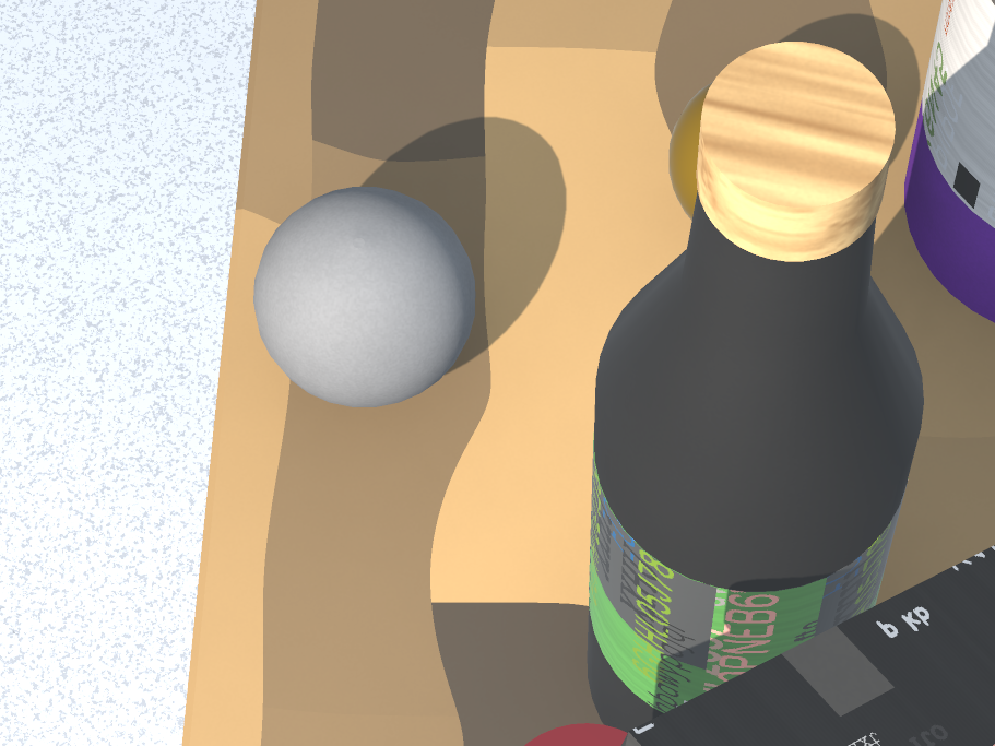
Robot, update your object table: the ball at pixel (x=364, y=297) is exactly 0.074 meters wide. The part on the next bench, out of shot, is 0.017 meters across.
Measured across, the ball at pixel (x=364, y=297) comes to 0.074 meters.
